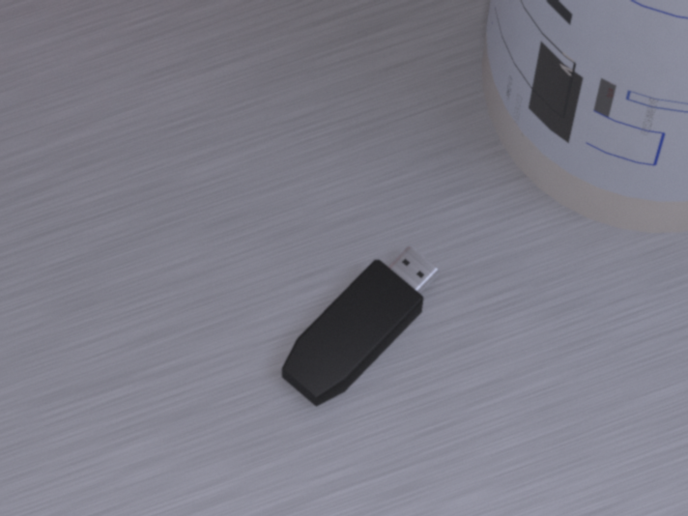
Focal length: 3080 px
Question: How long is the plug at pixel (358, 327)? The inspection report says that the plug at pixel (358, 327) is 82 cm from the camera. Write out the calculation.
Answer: Depth ~ 82.0 cm, as given
Edges: (297, 390), (424, 258)
Size in pixels = sqrt((424 - 297)**2 + (390 - 258)**2) = 183 px
Physical size = depth * size in pixels / focal length = 82.0 * 183 / 3080 = 4.9 cm
